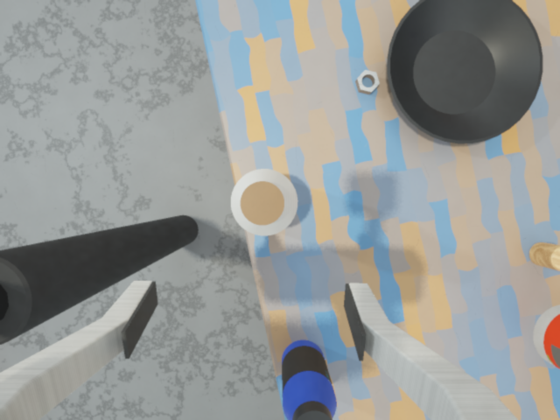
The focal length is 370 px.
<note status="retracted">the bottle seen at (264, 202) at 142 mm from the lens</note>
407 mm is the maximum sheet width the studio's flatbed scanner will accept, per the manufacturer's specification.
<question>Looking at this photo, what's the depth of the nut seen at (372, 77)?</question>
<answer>About 364 mm</answer>
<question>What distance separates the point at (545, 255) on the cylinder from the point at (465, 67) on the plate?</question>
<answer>About 196 mm</answer>
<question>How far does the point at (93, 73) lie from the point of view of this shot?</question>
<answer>About 1098 mm</answer>
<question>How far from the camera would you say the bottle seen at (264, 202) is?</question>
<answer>About 252 mm</answer>
